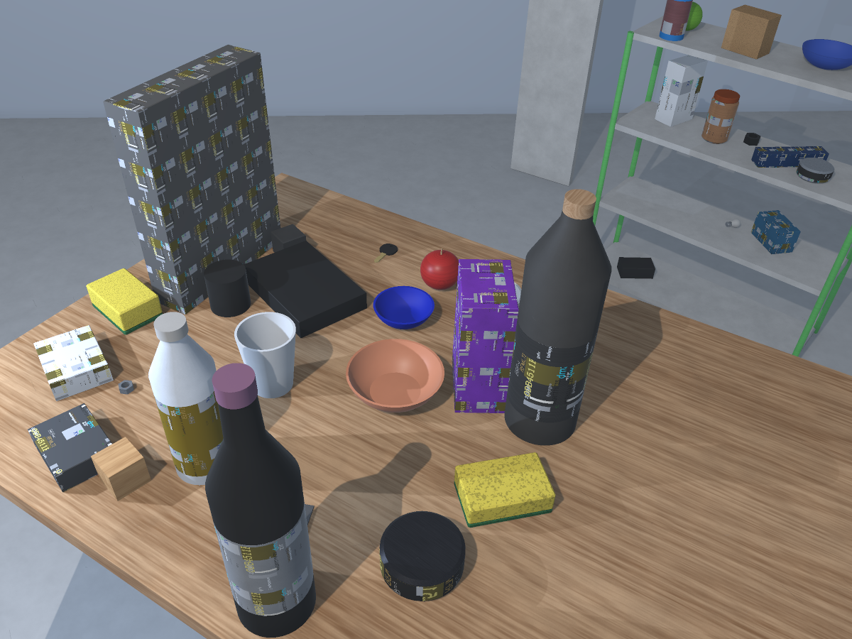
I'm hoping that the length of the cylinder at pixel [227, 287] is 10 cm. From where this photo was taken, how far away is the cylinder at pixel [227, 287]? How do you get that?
Real span ≈ 8.0 cm
Opposite edges: (222, 260), (233, 316)
Span in the image = √((233 - 222)² + (316 - 260)²) = 57 px
Focal length ≈ 750 px
Distance = focal length × real span / span in the image = 750 × 8.0 / 57 = 105.3 cm
